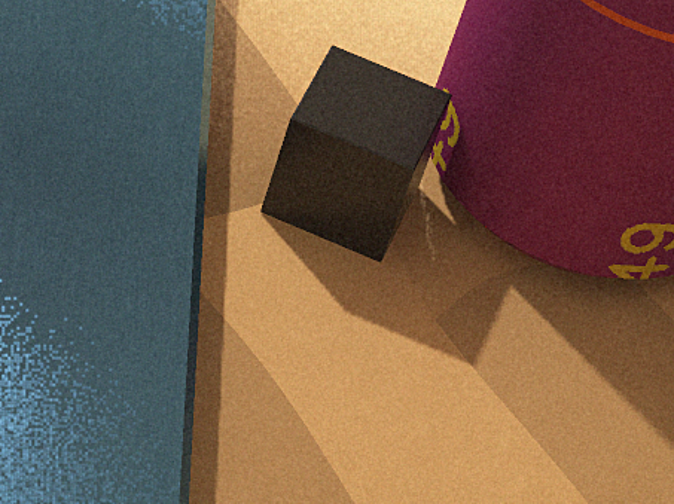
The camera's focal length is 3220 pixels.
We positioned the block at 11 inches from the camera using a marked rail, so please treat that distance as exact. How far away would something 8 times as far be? 88 inches.
